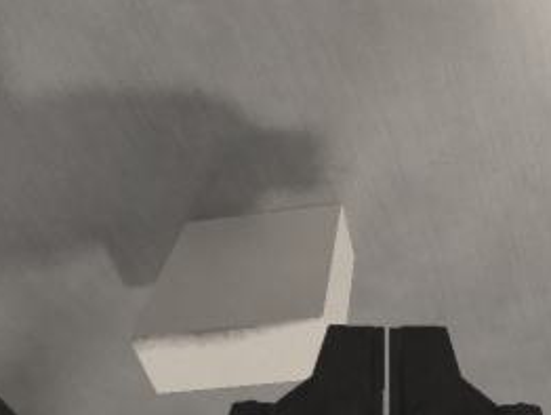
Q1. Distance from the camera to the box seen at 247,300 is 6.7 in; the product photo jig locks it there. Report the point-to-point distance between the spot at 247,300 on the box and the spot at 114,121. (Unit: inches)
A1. 2.7 in.

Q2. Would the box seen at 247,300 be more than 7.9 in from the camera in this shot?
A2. Nope.

